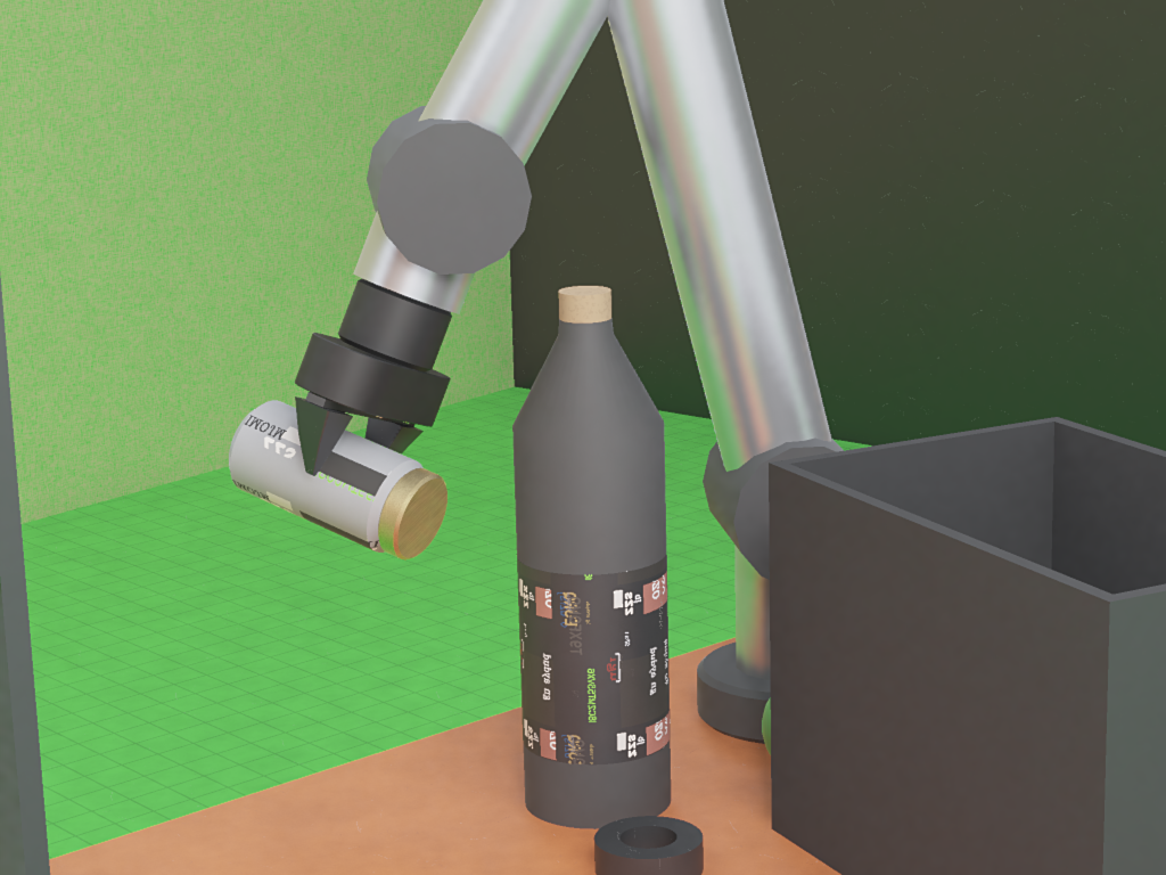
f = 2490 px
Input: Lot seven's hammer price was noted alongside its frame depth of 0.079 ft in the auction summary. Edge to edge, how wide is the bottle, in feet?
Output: The physical width of the bottle comes out to 0.3 ft.
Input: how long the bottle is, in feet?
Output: The overall length of the bottle works out to 1 ft.
